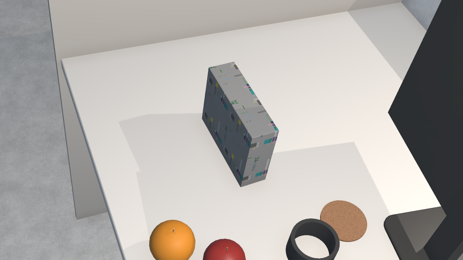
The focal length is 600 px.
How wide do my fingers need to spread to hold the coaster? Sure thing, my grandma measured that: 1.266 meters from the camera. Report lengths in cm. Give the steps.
Distance from the camera = 126.6 cm (given)
Edge pixels: (329, 202), (361, 237)
Size in the image = sqrt((361 - 329)**2 + (237 - 202)**2) = 47 px
Actual size = distance from the camera * size in the image / focal length = 126.6 * 47 / 600 = 9.9 cm
